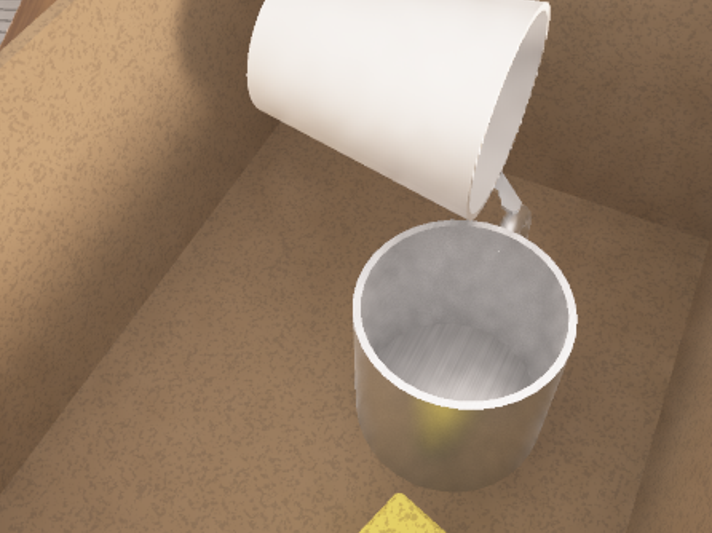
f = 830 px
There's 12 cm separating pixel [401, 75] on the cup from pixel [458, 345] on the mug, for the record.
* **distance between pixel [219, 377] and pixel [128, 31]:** 13 cm
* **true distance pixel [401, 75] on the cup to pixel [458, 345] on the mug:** 12 cm
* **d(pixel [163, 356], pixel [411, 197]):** 12.6 cm
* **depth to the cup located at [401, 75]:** 23.7 cm
